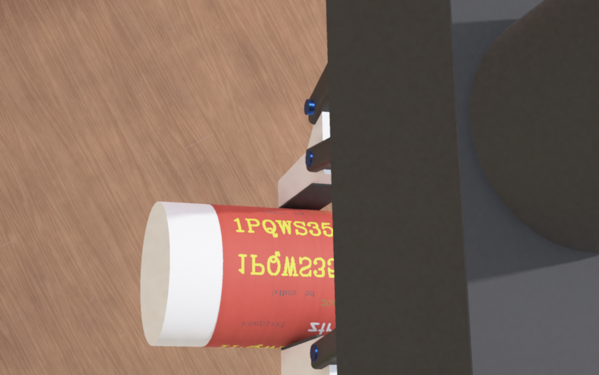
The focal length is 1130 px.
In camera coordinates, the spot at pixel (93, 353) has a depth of 131.6 centimeters.
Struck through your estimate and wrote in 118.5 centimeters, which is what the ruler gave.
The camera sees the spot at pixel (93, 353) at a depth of 118.5 centimeters.
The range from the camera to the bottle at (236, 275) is 28.6 centimeters.
